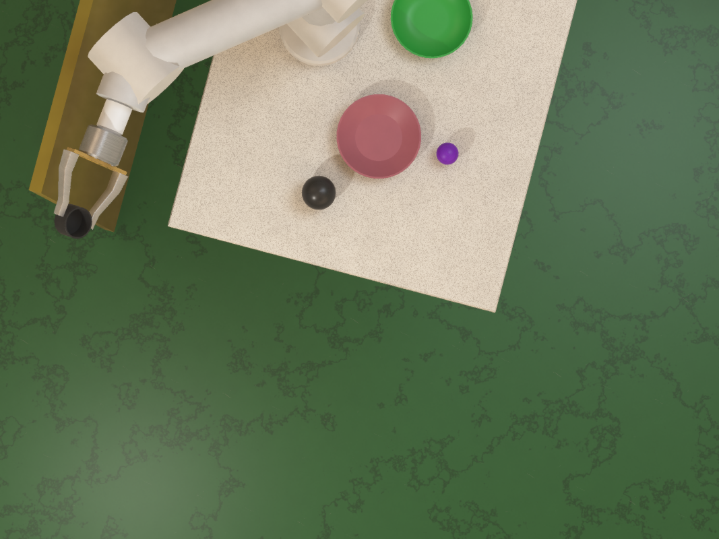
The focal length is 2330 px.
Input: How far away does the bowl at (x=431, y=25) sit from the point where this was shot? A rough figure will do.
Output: Around 3.9 metres.
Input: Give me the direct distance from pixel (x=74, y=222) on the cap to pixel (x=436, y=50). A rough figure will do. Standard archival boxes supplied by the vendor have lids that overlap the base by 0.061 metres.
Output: Around 0.7 metres.
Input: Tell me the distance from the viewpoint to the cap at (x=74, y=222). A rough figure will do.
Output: Around 3.6 metres.
